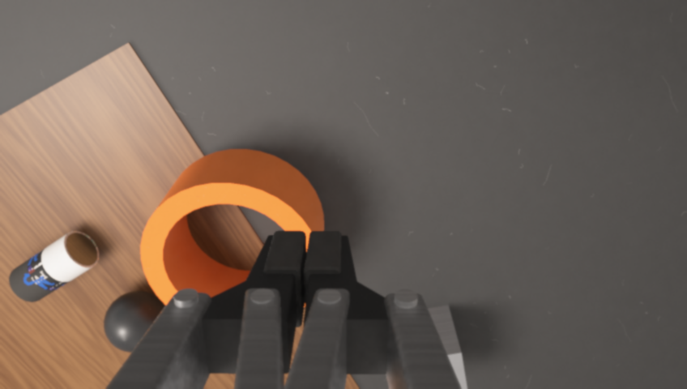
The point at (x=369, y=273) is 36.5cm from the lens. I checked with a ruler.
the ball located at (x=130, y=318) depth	33.8cm
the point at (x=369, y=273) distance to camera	36.5cm
